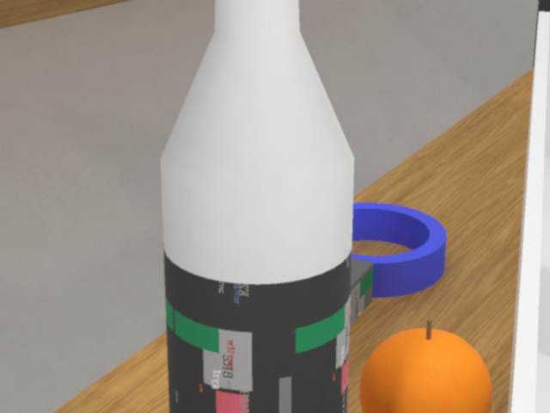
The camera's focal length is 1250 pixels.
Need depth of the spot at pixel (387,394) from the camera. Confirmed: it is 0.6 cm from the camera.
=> It looks closer to 0.6 m, so I'd double-check that 0.6 cm.
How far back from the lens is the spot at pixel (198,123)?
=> About 0.46 m
